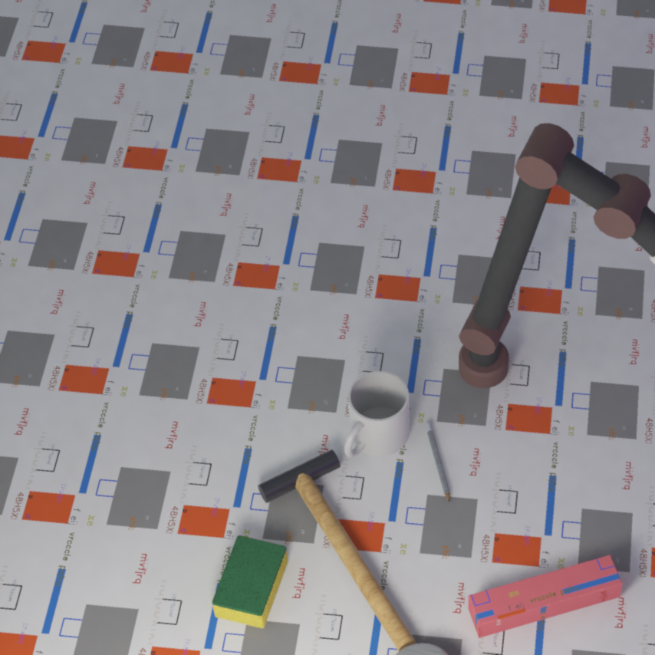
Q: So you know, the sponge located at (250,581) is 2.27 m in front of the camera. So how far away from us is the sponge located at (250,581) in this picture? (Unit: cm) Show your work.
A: Depth ≈ 227.0 cm (given)
No estimate is needed, so the answer is 227.0 cm.
